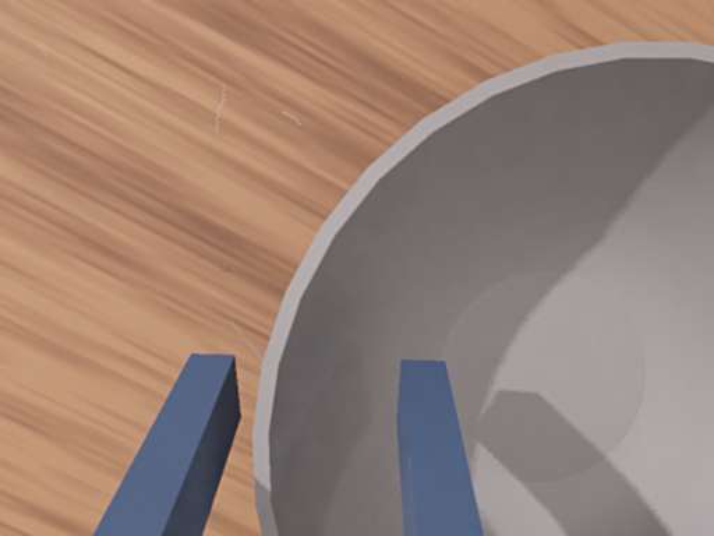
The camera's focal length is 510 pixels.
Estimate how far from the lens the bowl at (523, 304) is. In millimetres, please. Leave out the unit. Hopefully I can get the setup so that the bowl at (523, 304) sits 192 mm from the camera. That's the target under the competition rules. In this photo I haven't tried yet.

151

